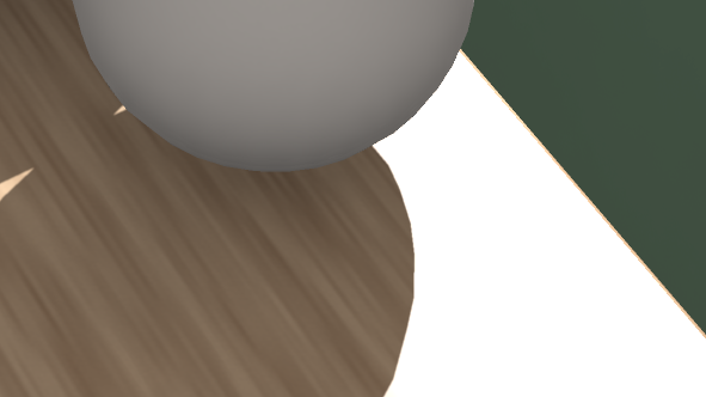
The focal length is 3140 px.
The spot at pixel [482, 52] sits 1.11m from the camera.
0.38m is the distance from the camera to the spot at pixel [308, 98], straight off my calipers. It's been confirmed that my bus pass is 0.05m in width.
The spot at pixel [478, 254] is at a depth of 0.4m.
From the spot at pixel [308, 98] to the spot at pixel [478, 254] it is 0.03m.
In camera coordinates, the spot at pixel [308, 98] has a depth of 0.38m.
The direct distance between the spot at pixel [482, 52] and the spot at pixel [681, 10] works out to 0.13m.
